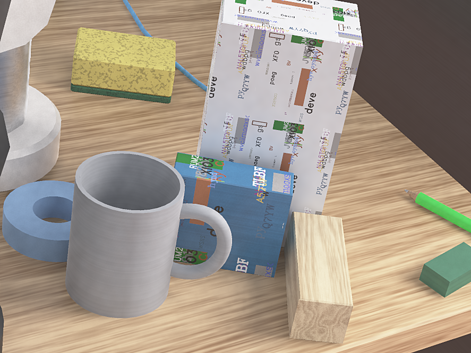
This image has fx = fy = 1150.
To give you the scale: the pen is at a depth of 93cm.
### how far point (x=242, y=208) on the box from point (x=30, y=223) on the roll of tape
14.7cm.

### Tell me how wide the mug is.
10.5cm.

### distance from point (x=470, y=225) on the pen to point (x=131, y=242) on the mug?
31.1cm.

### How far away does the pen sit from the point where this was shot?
93cm.

